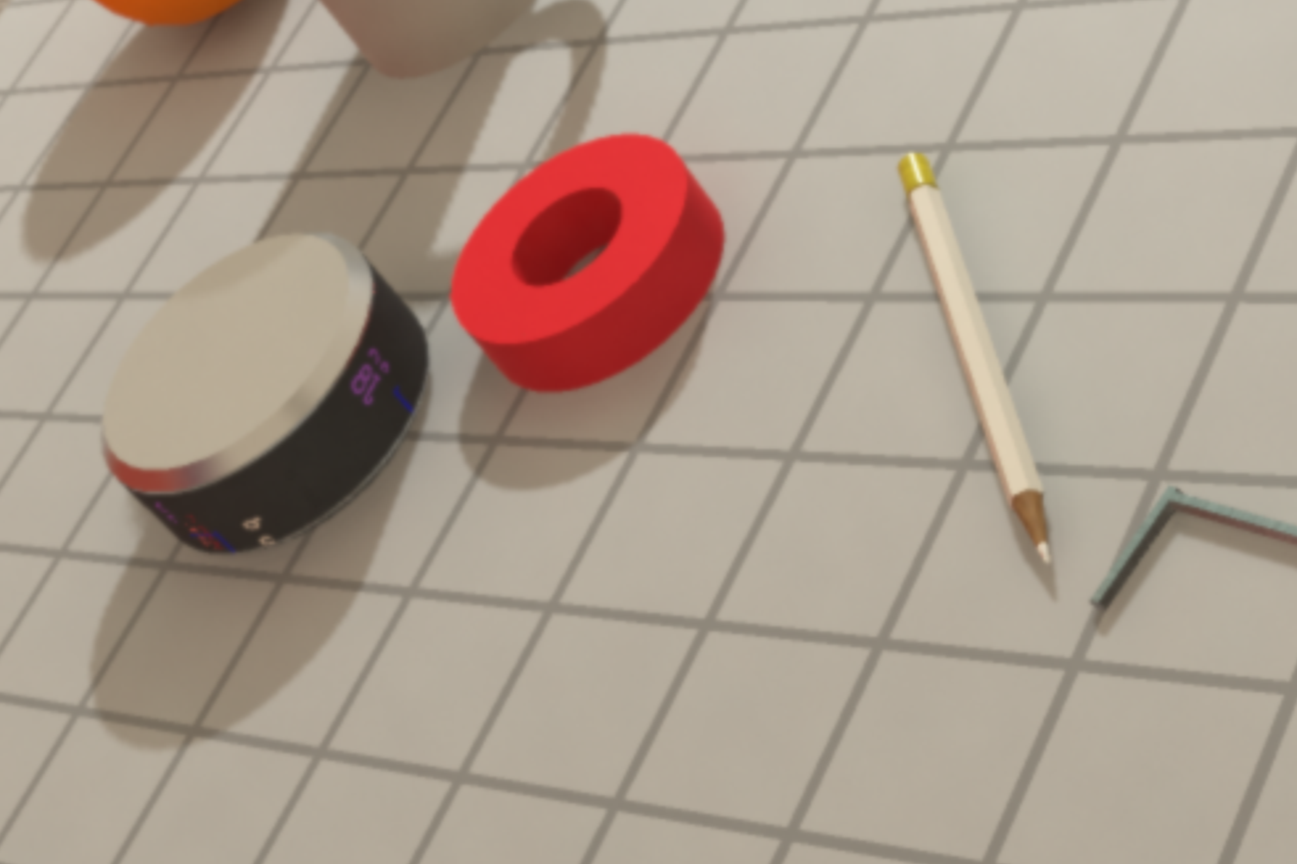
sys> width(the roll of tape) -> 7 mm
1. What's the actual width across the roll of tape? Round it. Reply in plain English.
That 7 mm doesn't fit this picture. I'd estimate 7 cm.
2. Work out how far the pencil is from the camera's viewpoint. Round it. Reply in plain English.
It's 58 cm away.
